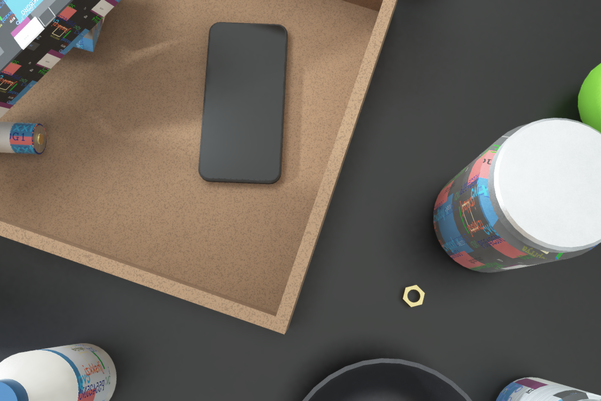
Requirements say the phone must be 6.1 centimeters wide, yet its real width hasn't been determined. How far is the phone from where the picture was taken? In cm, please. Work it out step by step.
Physical size ≈ 6.9 cm
Endpoints: (203, 101), (284, 105)
Apparent size = √((284 − 203)² + (105 − 101)²) = 81 px
Focal length ≈ 560 px
Depth = focal length × physical size / apparent size = 560 × 6.9 / 81 = 47.7 cm
